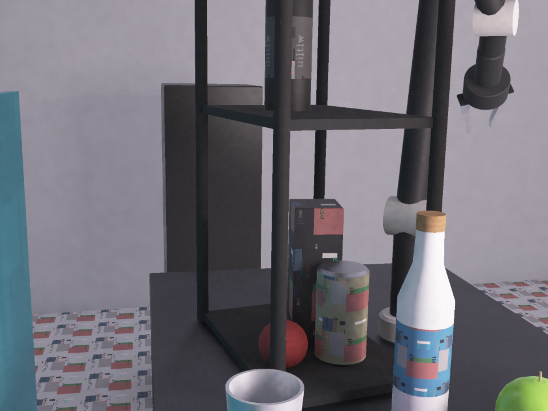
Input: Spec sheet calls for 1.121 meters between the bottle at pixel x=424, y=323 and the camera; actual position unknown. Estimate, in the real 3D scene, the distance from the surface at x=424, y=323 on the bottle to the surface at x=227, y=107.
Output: 0.399 meters
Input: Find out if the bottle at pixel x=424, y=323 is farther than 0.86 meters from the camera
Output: no
